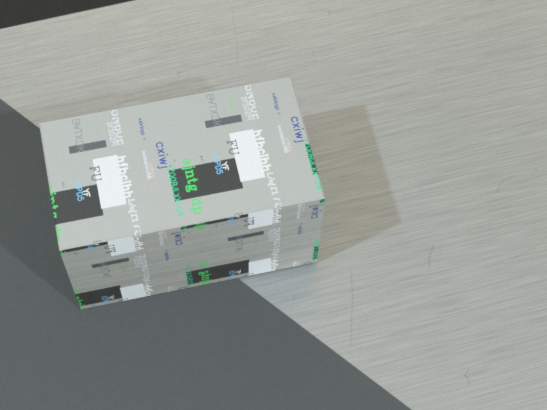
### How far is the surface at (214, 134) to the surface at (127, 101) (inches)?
4.4

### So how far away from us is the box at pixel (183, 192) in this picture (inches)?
20.6

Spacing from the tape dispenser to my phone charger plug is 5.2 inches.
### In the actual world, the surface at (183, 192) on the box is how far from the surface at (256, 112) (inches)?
2.1

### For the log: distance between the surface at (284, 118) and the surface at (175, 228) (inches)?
3

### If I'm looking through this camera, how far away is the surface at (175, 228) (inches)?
20.4

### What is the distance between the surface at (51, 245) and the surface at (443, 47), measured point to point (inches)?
9.8

